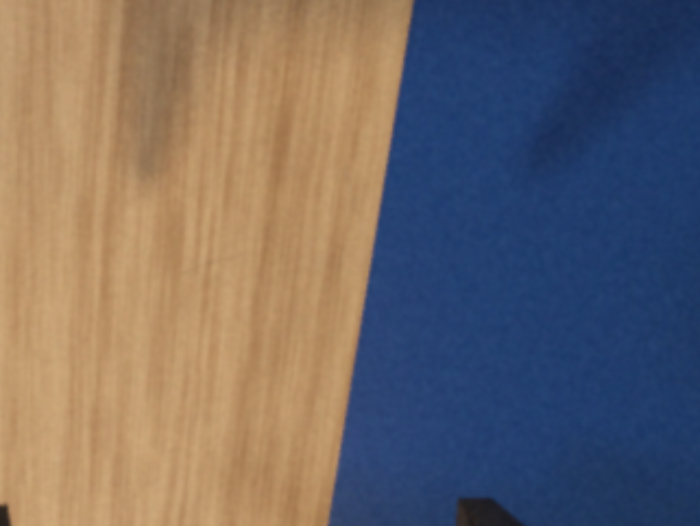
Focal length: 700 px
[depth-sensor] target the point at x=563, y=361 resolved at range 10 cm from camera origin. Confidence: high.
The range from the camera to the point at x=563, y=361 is 10 cm.
